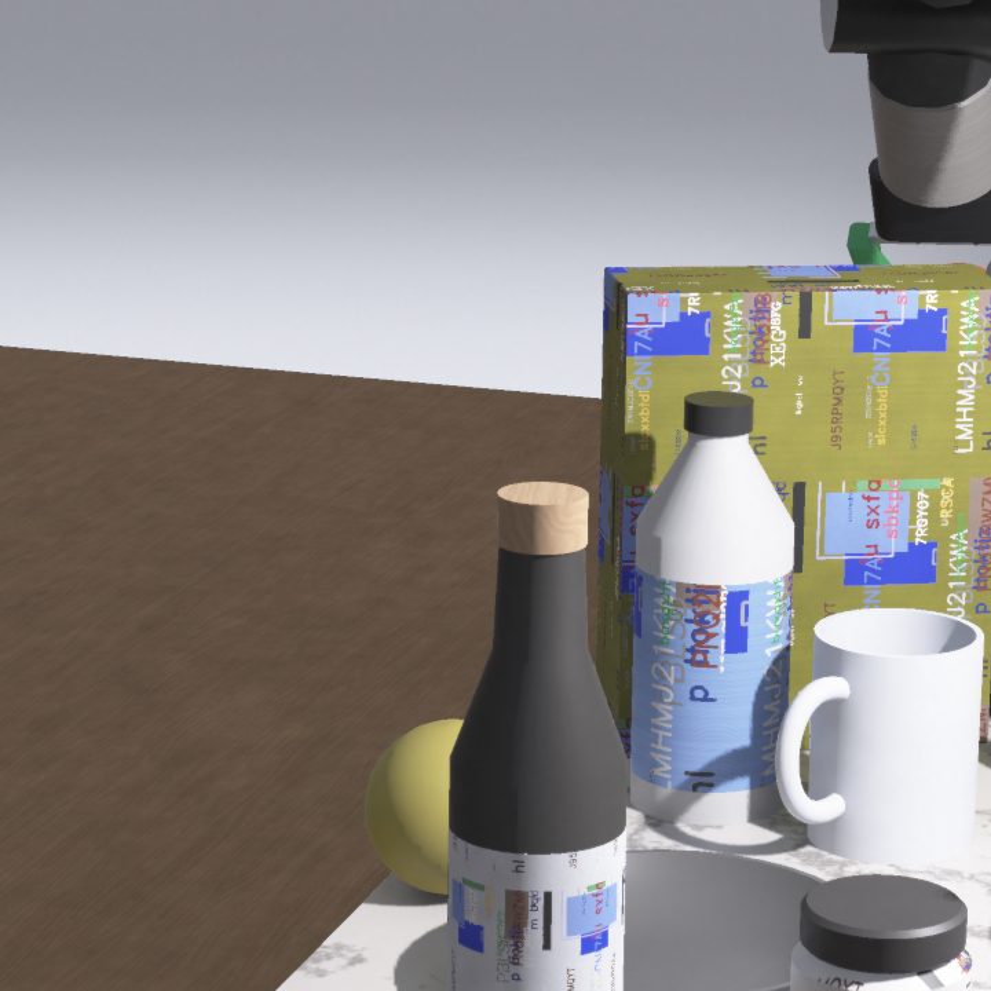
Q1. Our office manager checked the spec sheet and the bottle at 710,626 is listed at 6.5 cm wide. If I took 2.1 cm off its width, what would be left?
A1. 4.4 cm.

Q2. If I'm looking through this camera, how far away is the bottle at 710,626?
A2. 149 cm.

